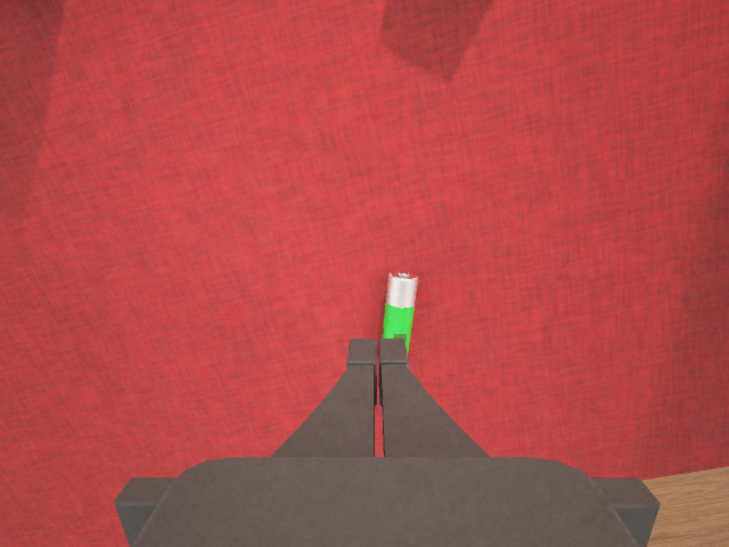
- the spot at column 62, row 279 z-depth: 18.1 centimeters
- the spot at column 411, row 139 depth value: 15.7 centimeters
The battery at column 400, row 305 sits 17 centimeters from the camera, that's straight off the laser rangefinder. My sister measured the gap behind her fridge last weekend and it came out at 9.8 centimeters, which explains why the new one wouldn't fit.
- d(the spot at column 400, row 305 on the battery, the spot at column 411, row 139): 8 centimeters
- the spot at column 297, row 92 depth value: 15.7 centimeters
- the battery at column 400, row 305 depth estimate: 17 centimeters
